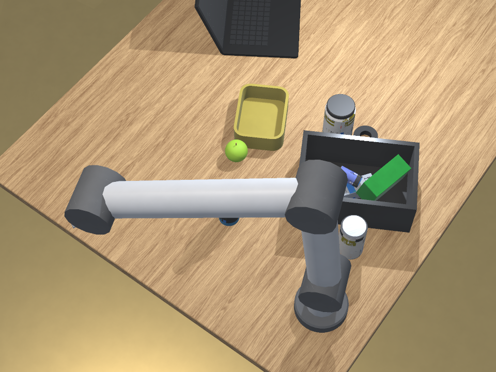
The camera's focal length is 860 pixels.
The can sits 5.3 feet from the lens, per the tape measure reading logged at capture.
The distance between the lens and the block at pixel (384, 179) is 5.5 feet.
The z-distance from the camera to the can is 5.3 feet.
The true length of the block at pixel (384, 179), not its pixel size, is 0.4 feet.
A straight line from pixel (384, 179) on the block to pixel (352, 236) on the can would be 0.5 feet long.
